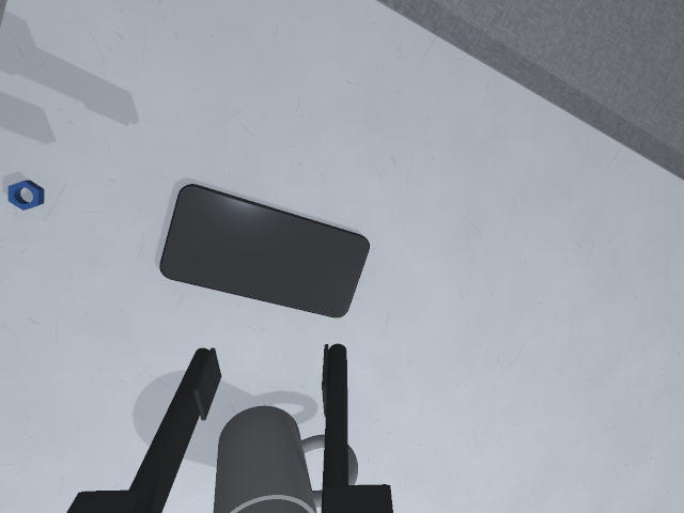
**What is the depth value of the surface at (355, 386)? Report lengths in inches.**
around 13.8in

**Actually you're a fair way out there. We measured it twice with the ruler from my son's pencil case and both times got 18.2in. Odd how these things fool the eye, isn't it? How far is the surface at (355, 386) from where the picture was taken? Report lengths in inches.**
18.2in

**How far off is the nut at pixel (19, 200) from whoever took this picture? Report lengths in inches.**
around 13.3in

